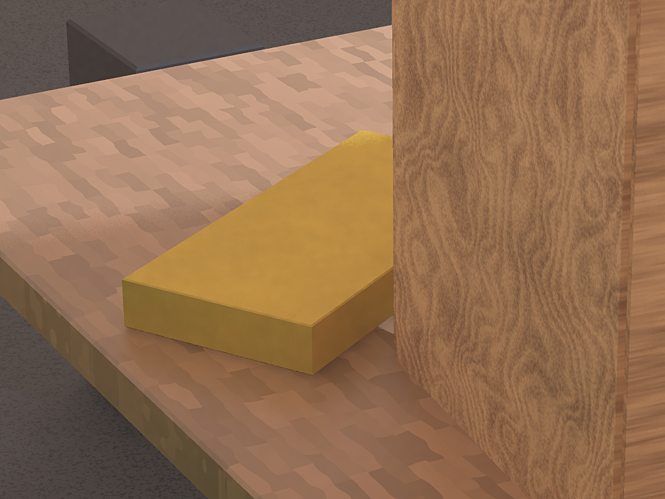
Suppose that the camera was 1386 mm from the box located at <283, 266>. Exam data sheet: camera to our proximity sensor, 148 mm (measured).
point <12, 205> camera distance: 1544 mm
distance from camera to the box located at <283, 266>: 1386 mm
